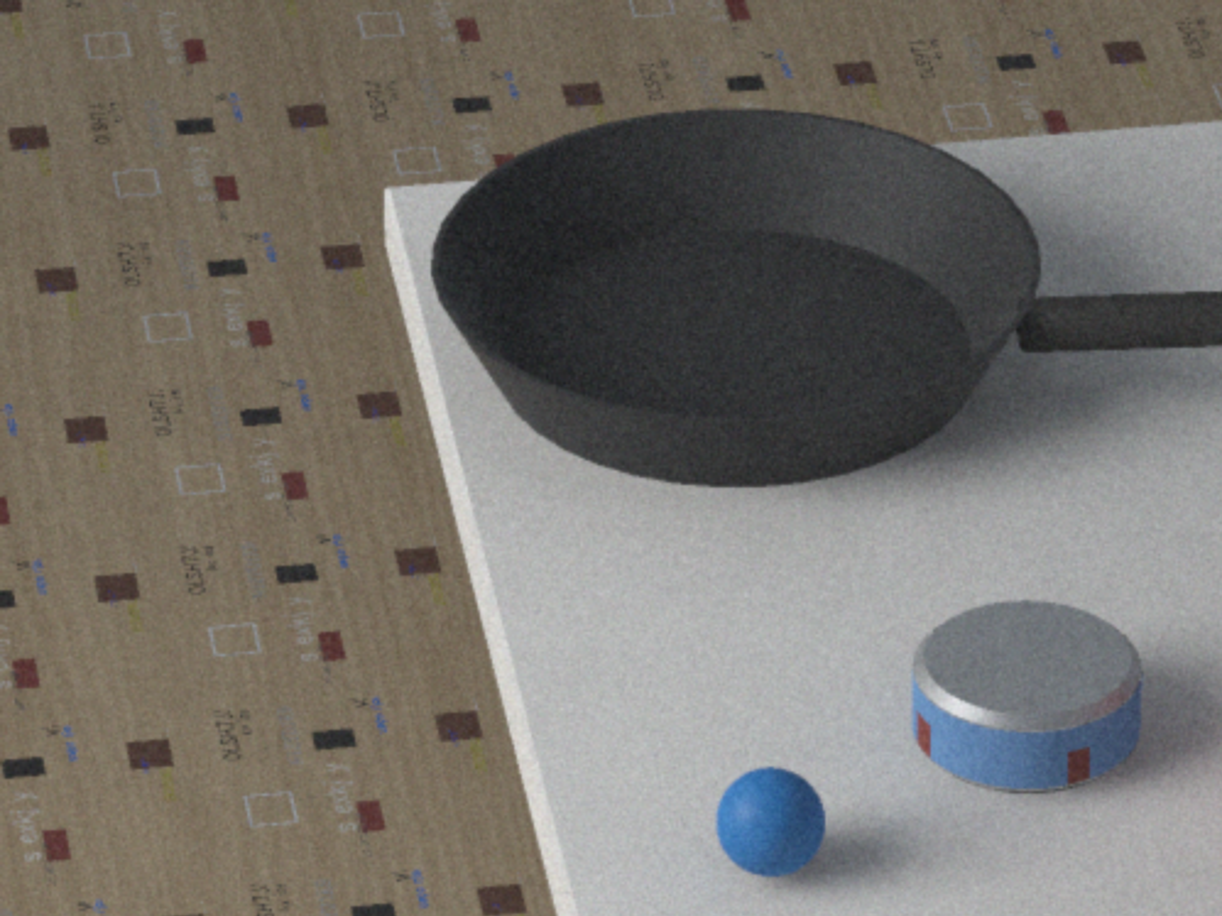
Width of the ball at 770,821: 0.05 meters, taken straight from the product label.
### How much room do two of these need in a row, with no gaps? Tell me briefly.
That would be 0.1 meters.

